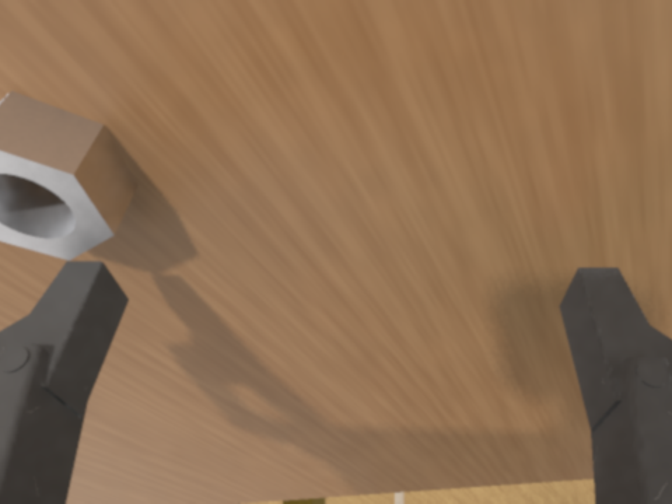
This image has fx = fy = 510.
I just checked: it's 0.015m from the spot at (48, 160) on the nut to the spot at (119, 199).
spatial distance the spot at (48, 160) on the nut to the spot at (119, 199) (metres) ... 0.015
